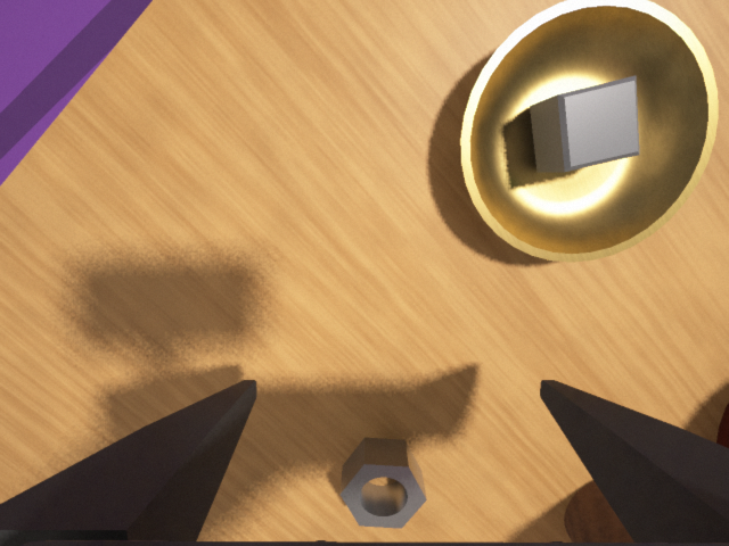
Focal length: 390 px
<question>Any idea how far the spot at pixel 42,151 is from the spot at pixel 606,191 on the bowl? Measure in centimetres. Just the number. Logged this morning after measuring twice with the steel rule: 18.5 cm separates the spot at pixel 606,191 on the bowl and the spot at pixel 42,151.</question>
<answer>18.5</answer>
